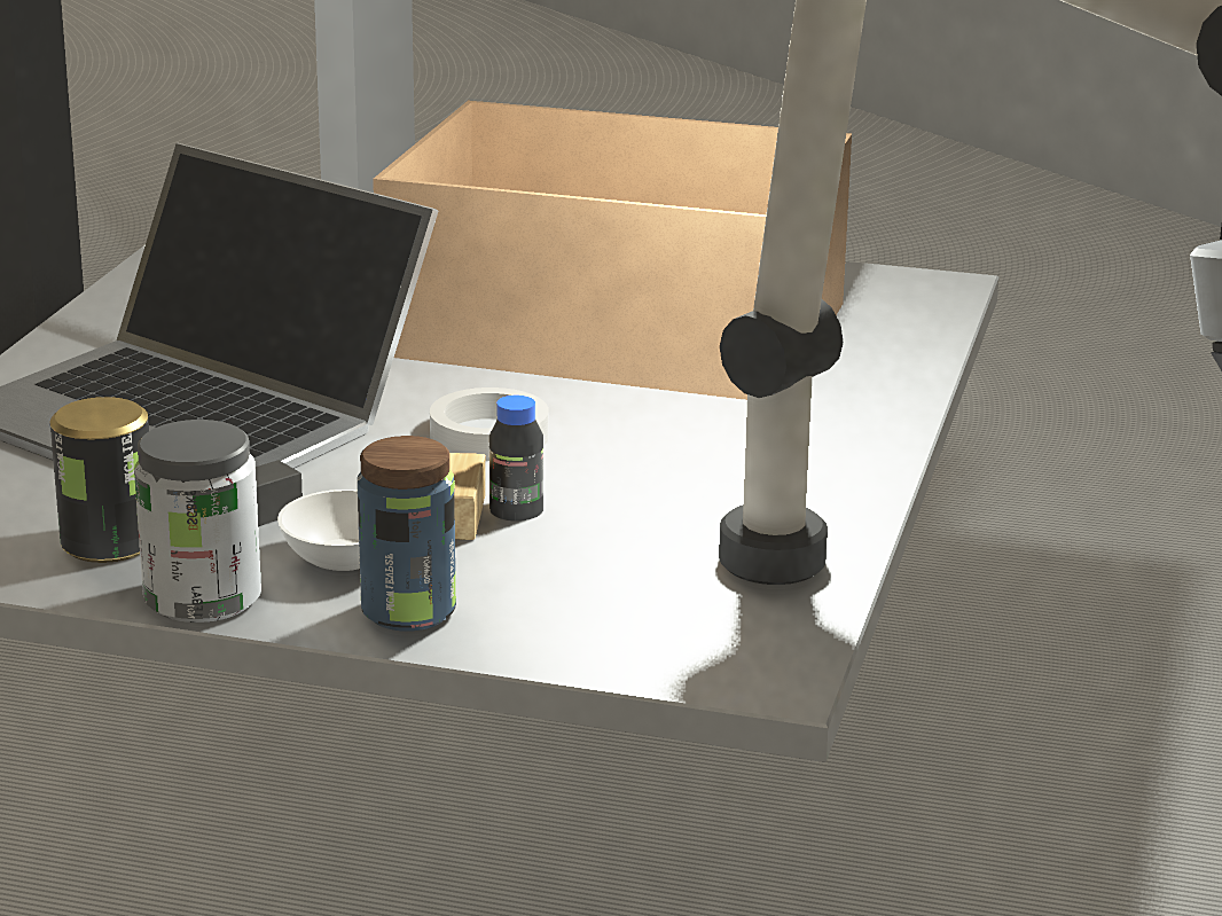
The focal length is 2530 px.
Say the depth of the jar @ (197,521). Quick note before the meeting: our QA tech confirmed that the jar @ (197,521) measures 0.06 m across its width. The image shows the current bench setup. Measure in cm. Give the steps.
True span: about 6.0 cm (as stated)
Edges: (138, 524), (257, 517)
Span in the image = sqrt((257 - 138)^2 + (524 - 517)^2) = 119 px
Distance from the camera = focal length * true span / span in the image = 2530 * 6.0 / 119 = 127.6 cm
